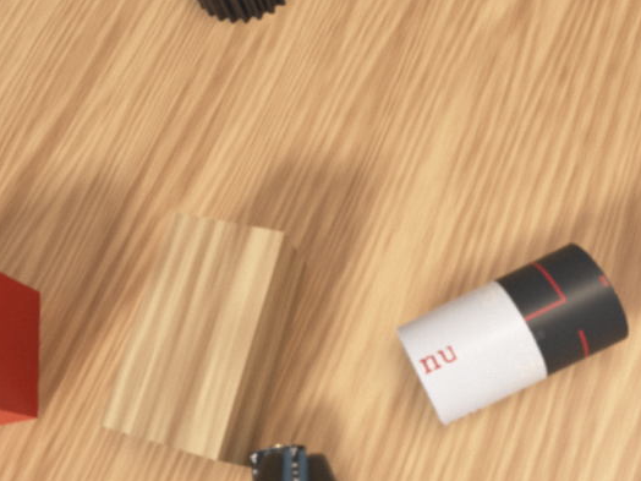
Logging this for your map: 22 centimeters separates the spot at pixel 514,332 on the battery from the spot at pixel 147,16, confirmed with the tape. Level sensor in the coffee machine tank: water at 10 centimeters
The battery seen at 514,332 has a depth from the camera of 21 centimeters.
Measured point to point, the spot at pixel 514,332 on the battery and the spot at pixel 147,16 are 22 centimeters apart.
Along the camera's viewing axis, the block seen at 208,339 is 22 centimeters out.
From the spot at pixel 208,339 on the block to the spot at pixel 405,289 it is 7 centimeters.
